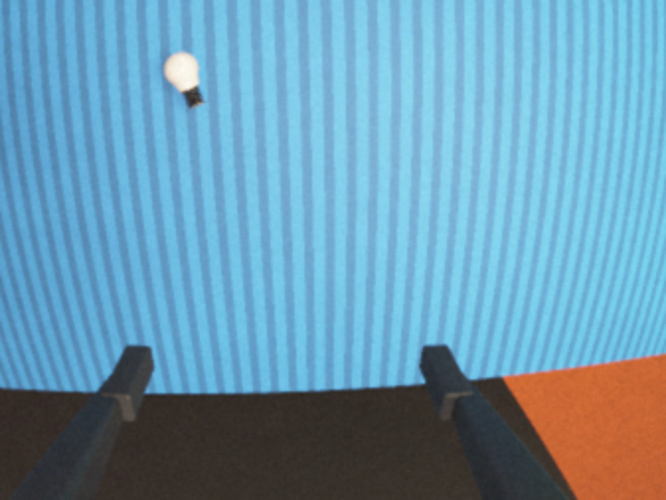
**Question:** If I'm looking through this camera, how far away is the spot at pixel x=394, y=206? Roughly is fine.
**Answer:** 30 centimetres.

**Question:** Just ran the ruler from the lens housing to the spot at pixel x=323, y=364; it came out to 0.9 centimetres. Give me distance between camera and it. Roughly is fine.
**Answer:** I think there's been a mix-up: it looks like 34 centimetres, not 0.9 centimetres.

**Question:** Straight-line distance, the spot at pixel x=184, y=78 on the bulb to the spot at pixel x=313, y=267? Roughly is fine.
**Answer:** 15 centimetres.

